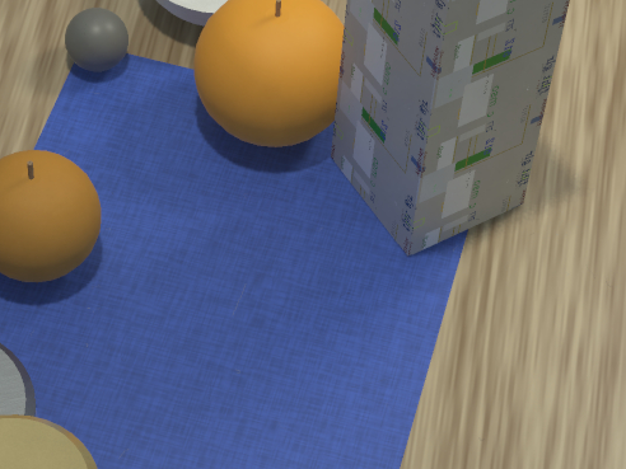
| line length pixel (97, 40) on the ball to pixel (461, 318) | 225 mm |
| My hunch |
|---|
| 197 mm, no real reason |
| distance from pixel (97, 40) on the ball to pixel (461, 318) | 225 mm |
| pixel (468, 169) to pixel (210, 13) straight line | 163 mm |
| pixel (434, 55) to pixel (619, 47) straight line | 224 mm |
